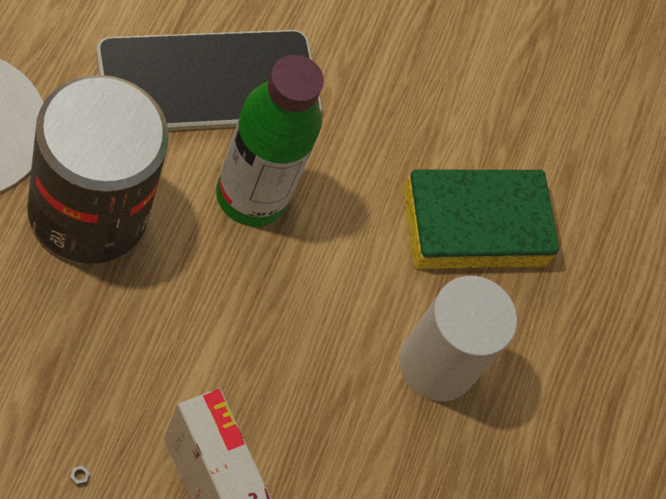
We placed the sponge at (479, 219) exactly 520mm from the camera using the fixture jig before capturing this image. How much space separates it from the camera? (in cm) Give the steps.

Depth ≈ 52.0 cm (your figure)
No estimate is needed, so the answer is 52.0 cm.
